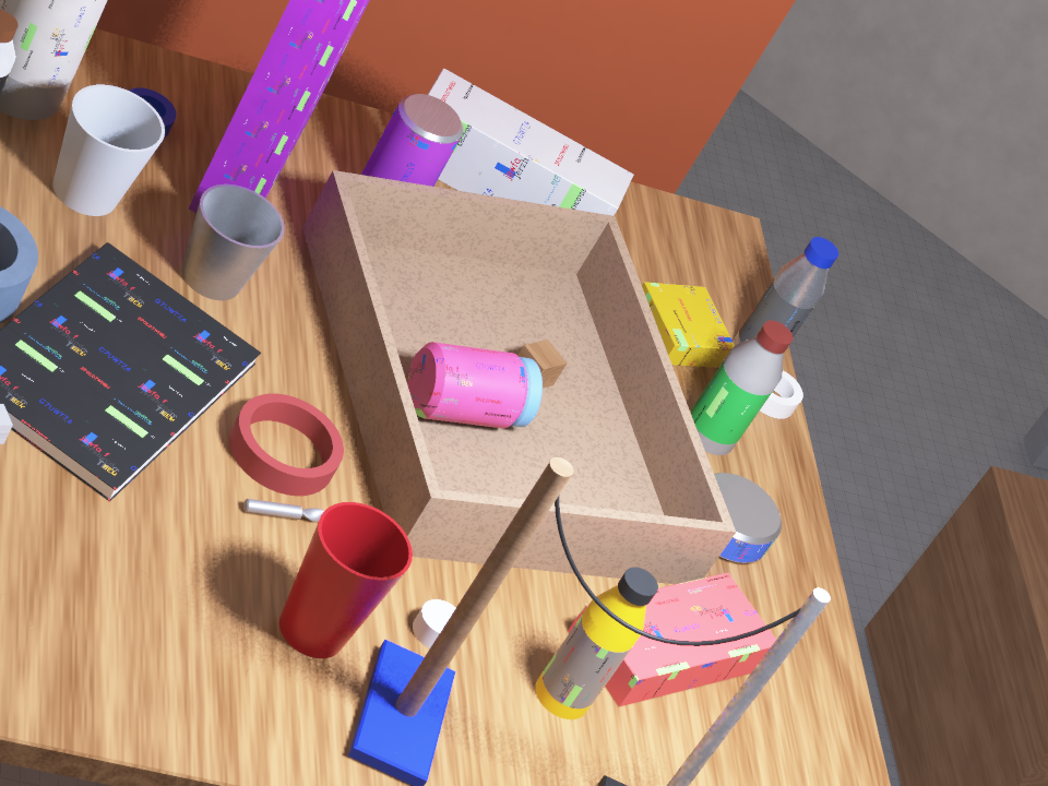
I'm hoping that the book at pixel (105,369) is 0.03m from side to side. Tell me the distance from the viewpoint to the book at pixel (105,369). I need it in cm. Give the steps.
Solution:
Actual size ≈ 17.3 cm
Opposite edges: (25, 309), (187, 428)
Apparent size = √((187 - 25)² + (428 - 309)²) = 201 px
Focal length ≈ 3050 px
Distance from the camera = focal length × actual size / apparent size = 3050 × 17.3 / 201 = 262.5 cm
